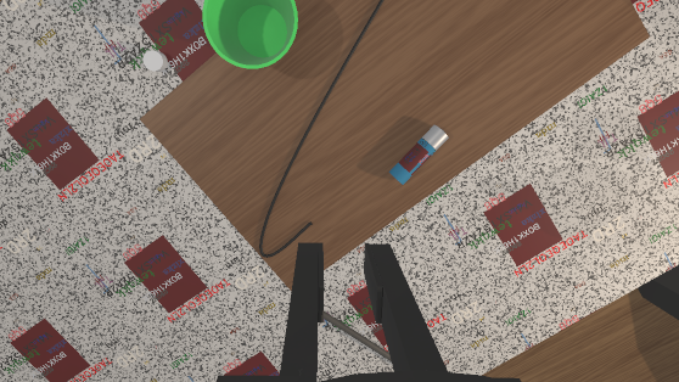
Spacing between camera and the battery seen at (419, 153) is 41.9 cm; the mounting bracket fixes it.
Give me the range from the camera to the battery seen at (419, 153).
41.9 cm.

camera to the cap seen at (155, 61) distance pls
Approx. 38.9 cm.

